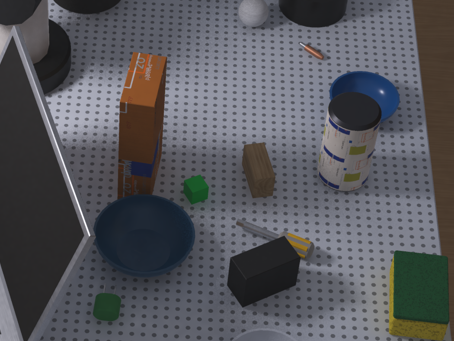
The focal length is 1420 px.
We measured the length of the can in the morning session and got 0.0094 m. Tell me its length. That 0.0094 m doesn't fit this picture. I'd estimate 0.13 m.
